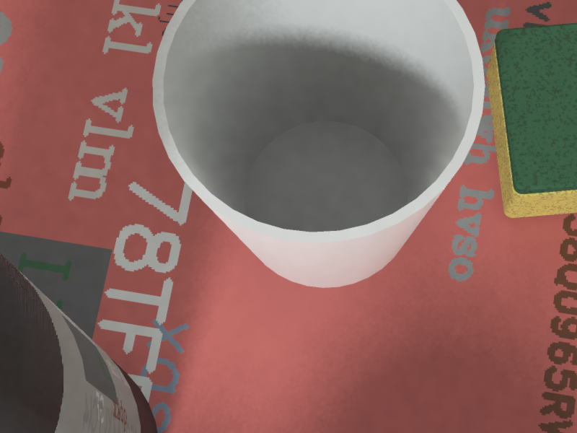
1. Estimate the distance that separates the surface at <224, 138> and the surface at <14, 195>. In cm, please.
That's roughly 9.1 cm.
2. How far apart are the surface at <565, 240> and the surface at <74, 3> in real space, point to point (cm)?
About 20.3 cm apart.
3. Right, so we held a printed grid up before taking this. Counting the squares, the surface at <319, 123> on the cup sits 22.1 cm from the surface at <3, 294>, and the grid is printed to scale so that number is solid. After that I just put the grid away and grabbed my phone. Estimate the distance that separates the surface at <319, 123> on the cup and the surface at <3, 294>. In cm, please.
It's 22.1 cm, as stated.
